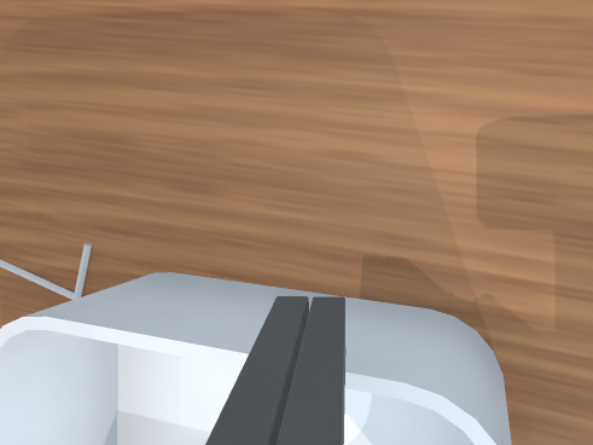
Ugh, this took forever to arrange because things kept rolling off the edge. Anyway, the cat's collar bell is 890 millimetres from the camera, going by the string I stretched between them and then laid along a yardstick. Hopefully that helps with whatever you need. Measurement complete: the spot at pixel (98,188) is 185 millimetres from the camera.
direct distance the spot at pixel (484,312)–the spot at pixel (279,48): 108 millimetres
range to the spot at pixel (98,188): 185 millimetres
